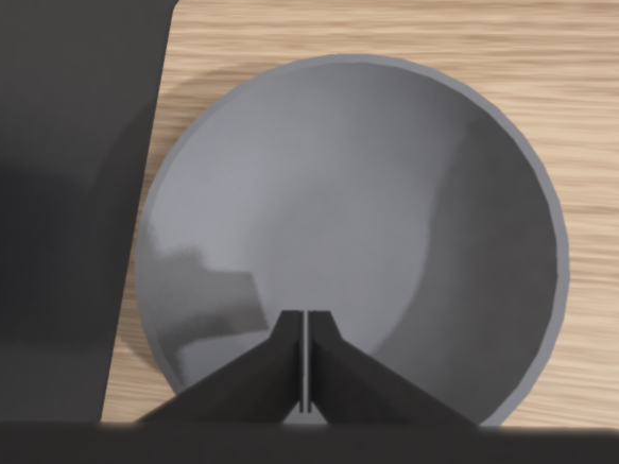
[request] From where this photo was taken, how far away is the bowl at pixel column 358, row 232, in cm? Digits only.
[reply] 15.6
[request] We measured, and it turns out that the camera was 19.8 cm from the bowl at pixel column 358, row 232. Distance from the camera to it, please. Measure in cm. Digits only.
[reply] 19.8
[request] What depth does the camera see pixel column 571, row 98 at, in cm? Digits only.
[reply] 20.4
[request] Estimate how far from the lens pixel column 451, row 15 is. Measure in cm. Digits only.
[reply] 22
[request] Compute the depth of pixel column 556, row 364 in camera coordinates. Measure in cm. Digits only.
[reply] 18.2
